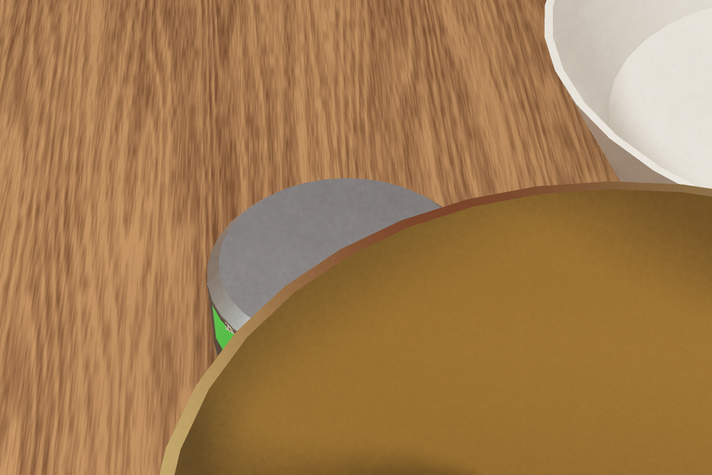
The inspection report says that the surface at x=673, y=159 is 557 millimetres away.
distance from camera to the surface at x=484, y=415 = 409 millimetres.
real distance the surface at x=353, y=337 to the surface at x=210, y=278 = 115 millimetres.
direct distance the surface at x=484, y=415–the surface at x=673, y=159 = 188 millimetres.
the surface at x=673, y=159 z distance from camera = 557 millimetres.
